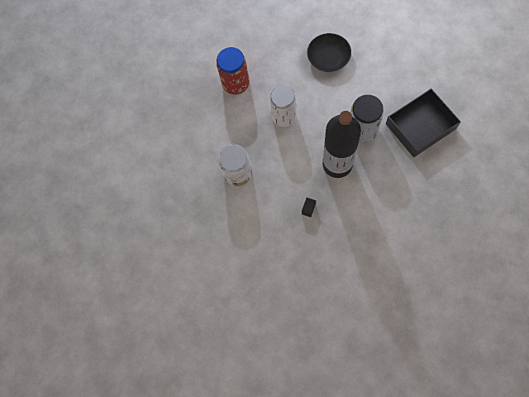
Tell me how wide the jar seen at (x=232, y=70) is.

0.08 m

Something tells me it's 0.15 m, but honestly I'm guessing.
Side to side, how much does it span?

0.08 m

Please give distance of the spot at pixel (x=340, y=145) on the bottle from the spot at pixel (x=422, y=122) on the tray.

0.39 m

